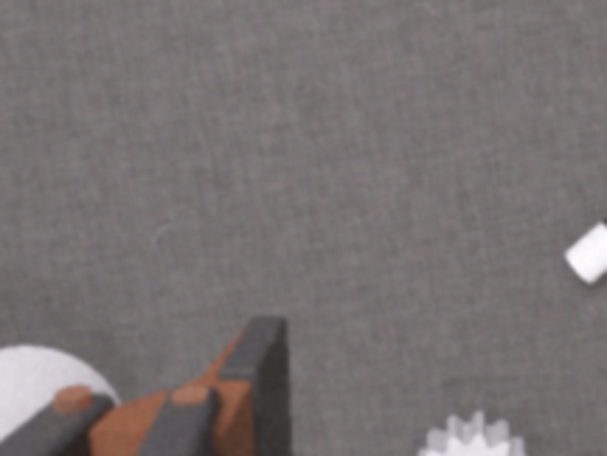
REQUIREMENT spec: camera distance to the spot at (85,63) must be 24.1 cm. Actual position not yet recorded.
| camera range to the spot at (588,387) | 32.4 cm |
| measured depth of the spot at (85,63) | 32.5 cm |
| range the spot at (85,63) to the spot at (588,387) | 22.4 cm |
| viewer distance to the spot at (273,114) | 31.7 cm |
